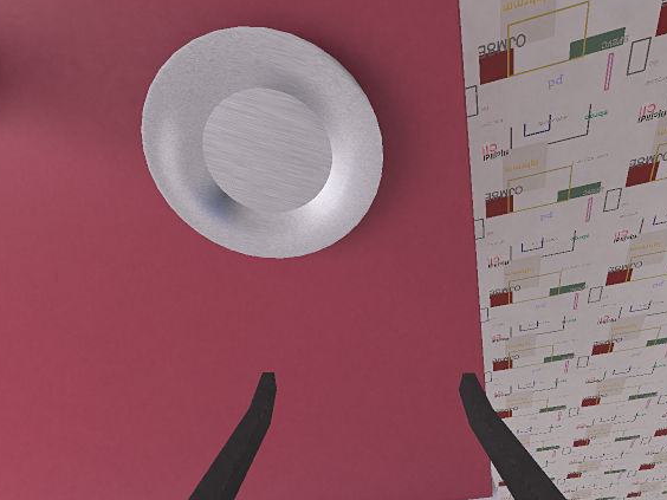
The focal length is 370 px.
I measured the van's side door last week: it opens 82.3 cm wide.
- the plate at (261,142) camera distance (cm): 29.8
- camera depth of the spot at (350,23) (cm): 25.3
